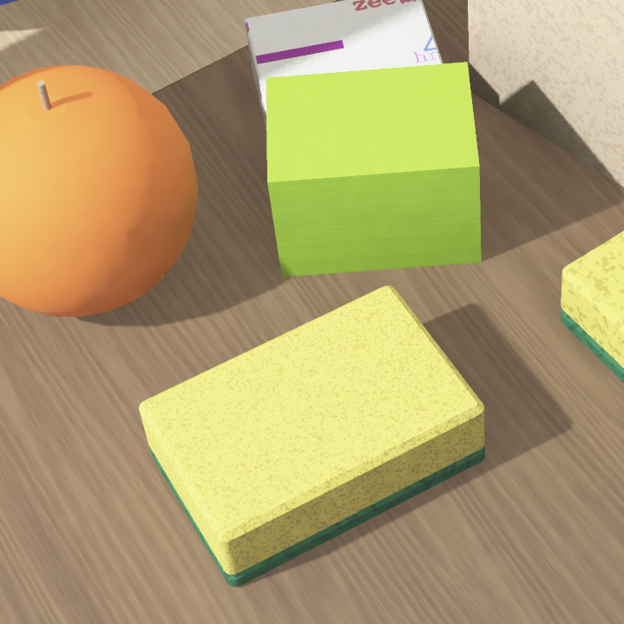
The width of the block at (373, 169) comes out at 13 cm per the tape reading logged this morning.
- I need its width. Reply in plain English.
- Width-wise, the block at (373, 169) comes in at 13 cm.
